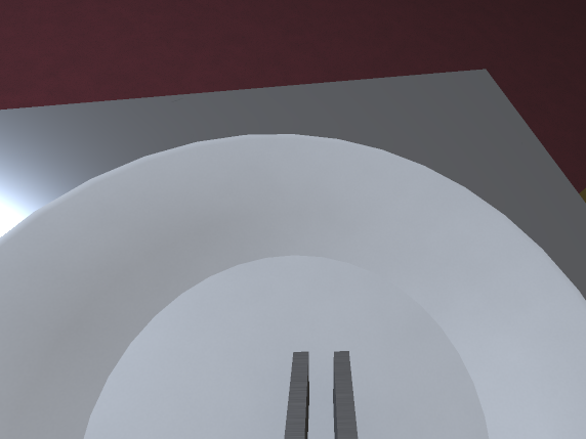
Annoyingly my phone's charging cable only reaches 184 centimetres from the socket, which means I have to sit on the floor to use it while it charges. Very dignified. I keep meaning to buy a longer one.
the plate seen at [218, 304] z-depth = 15 centimetres.
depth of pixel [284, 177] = 16 centimetres.
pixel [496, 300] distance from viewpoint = 14 centimetres.
